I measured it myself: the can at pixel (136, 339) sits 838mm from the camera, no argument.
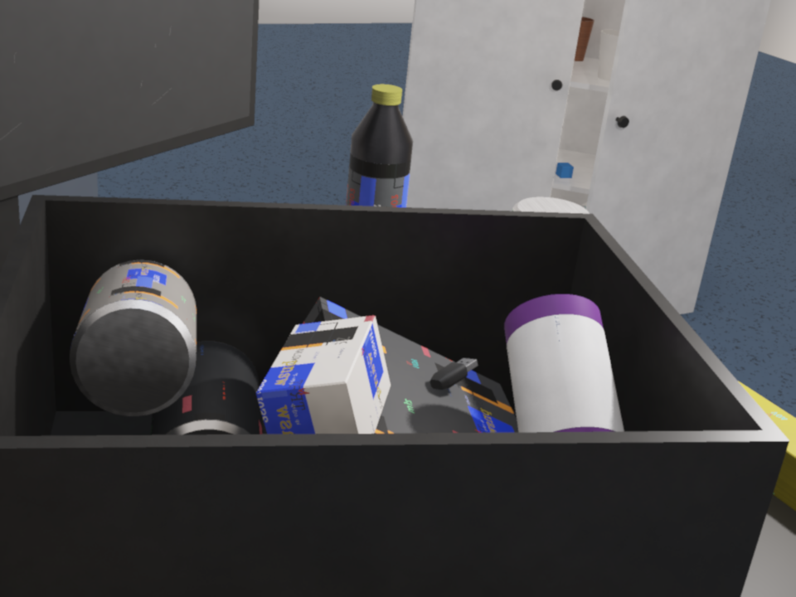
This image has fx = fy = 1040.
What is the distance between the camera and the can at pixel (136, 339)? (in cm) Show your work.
Distance from the camera = 83.8 cm (as stated)
So the depth is 83.8 cm.
